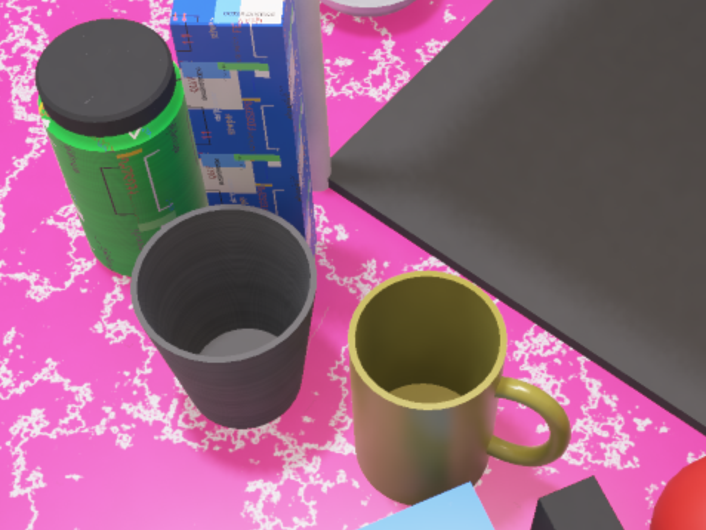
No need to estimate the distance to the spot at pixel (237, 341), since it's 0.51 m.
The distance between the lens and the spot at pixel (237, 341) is 0.51 m.
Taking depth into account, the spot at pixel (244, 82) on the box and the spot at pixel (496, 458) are 0.17 m apart.
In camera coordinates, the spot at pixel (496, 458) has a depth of 0.46 m.
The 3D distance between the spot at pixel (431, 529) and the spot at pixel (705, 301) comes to 0.16 m.
